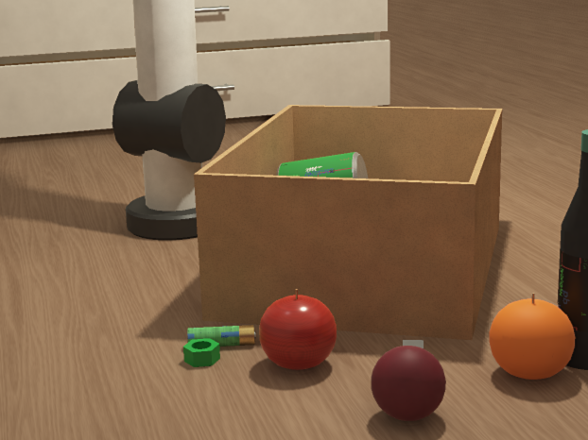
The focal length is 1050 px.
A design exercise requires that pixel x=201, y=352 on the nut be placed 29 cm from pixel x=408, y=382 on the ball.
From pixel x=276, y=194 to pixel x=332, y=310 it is 14 cm.
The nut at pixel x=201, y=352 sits 105 cm from the camera.
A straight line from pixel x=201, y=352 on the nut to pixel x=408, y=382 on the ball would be 25 cm long.
